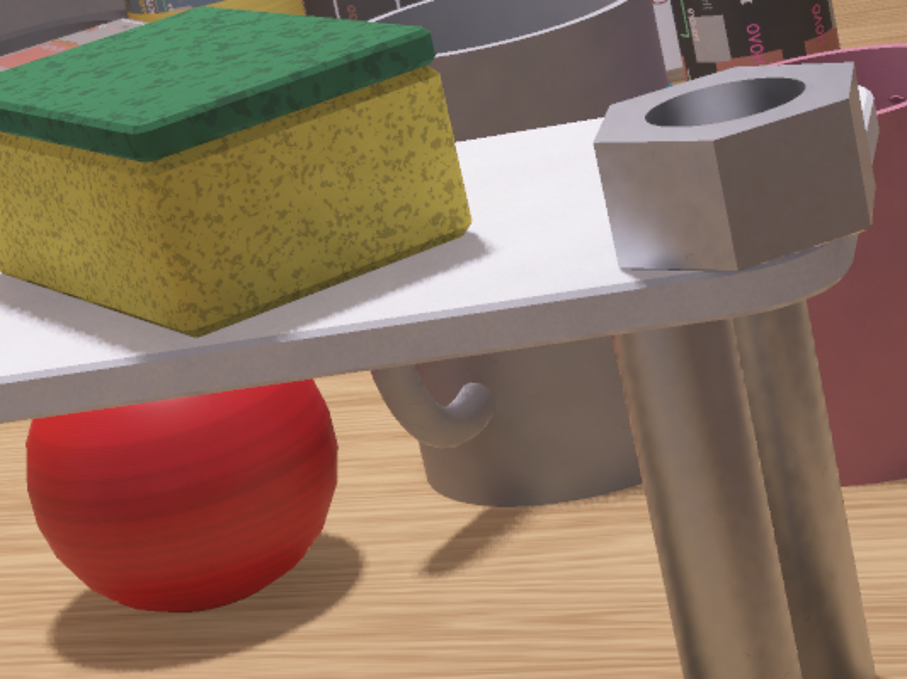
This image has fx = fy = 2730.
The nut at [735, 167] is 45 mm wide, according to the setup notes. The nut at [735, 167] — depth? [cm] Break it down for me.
True span ≈ 4.5 cm (from the question)
Edge pixels: (605, 196), (867, 142)
Apparent span = √((867 − 605)² + (196 − 142)²) = 268 px
Distance = focal length × true span ÷ apparent span = 2730 × 4.5 ÷ 268 = 45.8 cm
